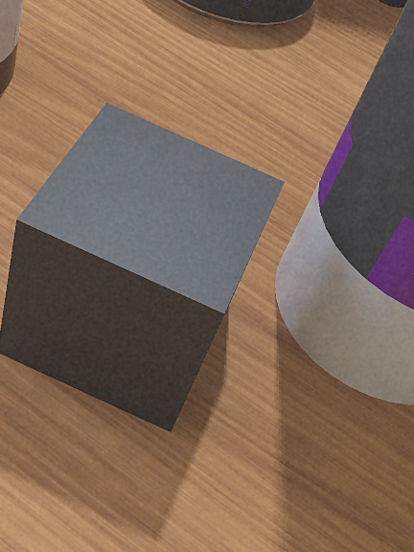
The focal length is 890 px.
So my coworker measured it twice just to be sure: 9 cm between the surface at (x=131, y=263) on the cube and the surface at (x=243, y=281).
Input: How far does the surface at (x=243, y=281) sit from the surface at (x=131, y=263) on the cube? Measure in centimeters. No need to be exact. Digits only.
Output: 9
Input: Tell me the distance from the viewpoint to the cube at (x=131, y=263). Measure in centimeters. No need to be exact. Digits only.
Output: 22
